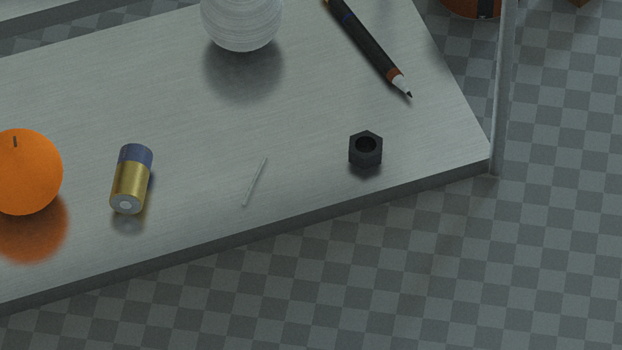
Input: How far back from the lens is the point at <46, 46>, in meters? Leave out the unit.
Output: 2.15
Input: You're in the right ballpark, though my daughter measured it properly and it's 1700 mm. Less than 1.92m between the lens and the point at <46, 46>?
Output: Yes
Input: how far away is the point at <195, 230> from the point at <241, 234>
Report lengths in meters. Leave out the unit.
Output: 0.03
